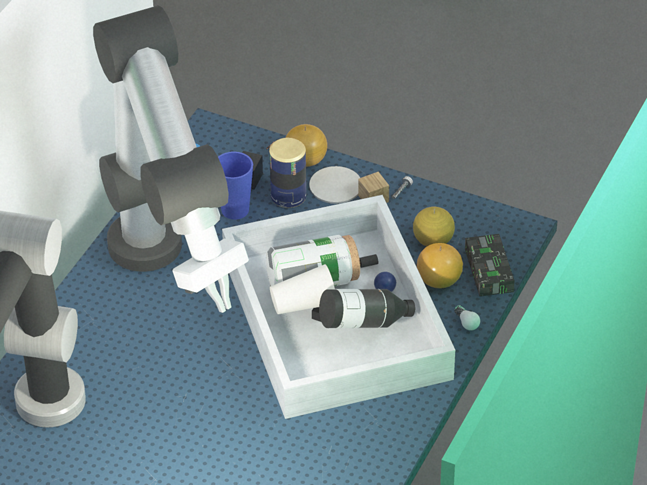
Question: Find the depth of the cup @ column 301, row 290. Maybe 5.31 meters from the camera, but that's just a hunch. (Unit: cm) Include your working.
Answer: True size ≈ 5.9 cm
Edge pixels: (296, 276), (309, 308)
Size in the image = √((309 − 296)² + (308 − 276)²) = 35 px
Focal length ≈ 2240 px
Depth = focal length × true size ÷ size in the image = 2240 × 5.9 ÷ 35 = 377.6 cm
